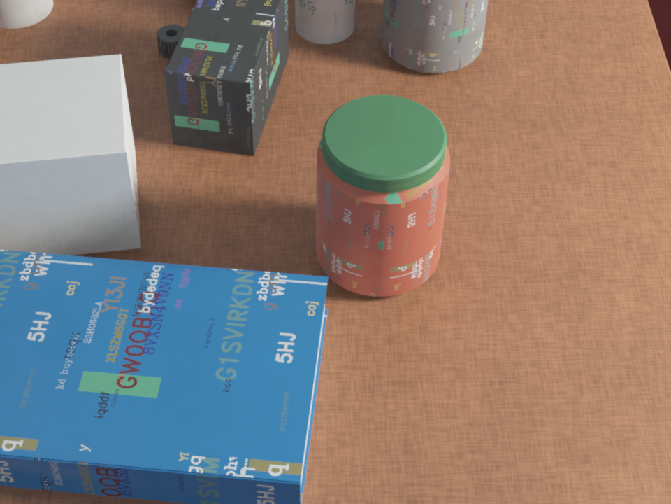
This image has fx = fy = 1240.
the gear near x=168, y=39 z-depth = 103.3 cm
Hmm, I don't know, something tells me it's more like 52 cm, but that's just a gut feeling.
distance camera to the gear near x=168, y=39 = 103.3 cm
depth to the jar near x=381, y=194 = 79.7 cm
